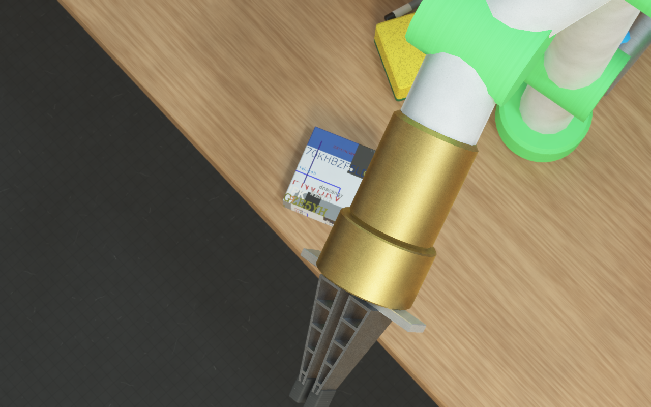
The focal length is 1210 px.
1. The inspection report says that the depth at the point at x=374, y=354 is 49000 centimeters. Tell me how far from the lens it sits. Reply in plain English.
49000 centimeters can't be right. It looks like about 209.8 centimeters.
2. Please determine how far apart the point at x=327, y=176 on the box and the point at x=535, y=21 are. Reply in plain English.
I get 46.3 centimeters.
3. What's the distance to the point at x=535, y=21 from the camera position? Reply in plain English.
72.9 centimeters, roughly.
